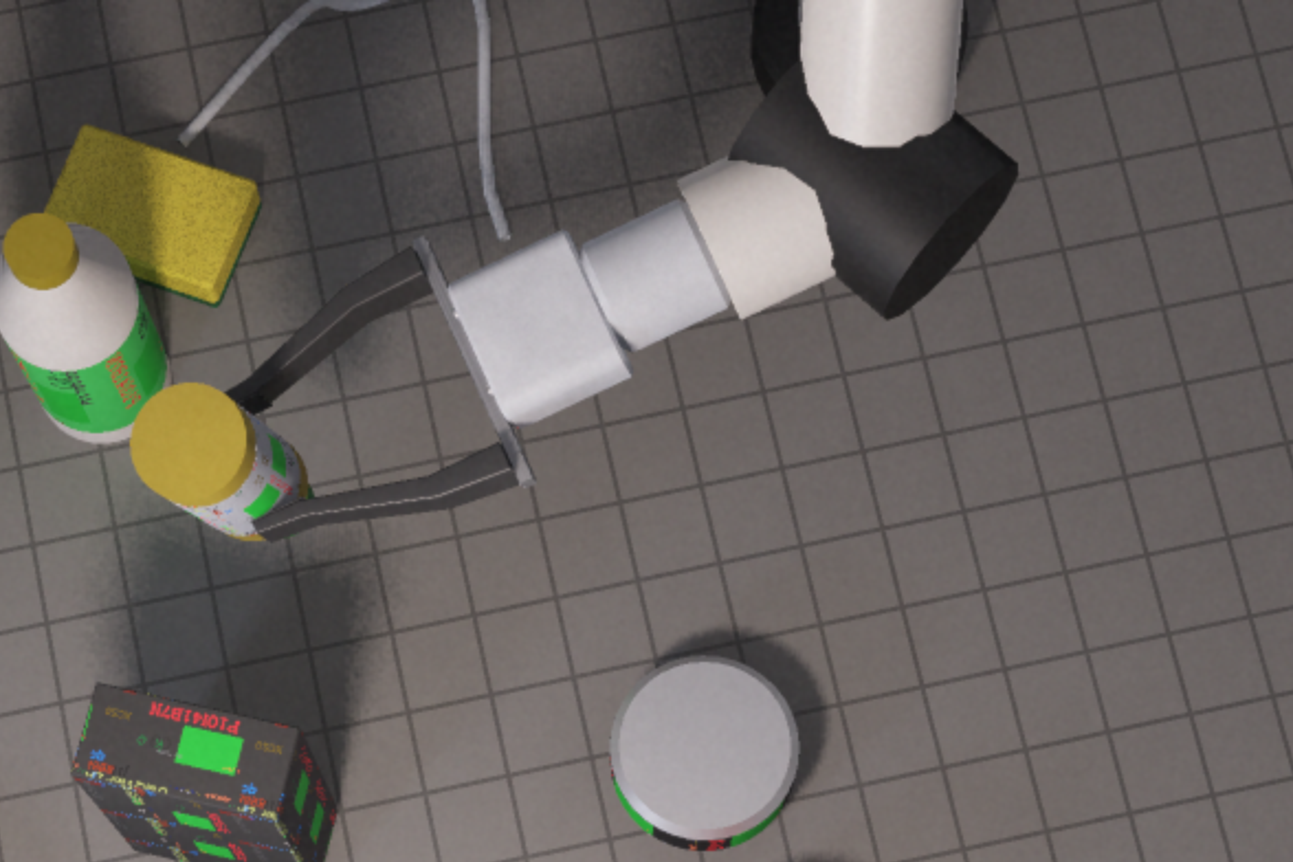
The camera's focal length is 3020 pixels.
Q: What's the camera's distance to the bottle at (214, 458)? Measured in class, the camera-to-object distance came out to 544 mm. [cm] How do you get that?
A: Distance from the camera ≈ 54.4 cm (given)
There's nothing to calculate: the depth is 54.4 cm.
